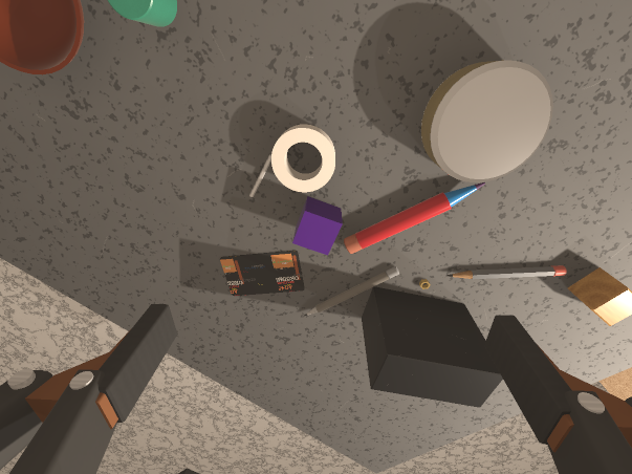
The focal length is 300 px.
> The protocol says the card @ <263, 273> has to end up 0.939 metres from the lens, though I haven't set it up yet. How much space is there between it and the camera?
0.329 metres.
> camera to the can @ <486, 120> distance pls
0.213 metres.
